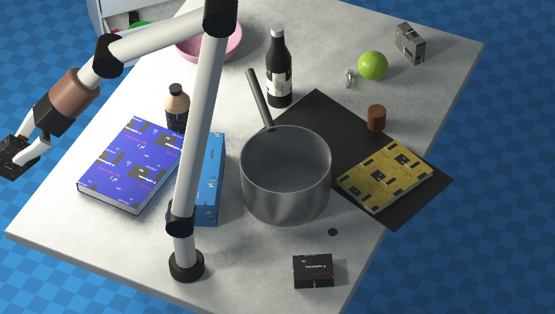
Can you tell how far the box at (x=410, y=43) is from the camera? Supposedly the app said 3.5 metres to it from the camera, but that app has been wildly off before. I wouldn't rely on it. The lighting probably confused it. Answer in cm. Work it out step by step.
Actual span ≈ 9.8 cm
Edges: (396, 29), (424, 57)
Apparent span = √((424 - 396)² + (57 - 29)²) = 40 px
Focal length ≈ 1260 px
Depth = focal length × actual span / apparent span = 1260 × 9.8 / 40 = 308.7 cm
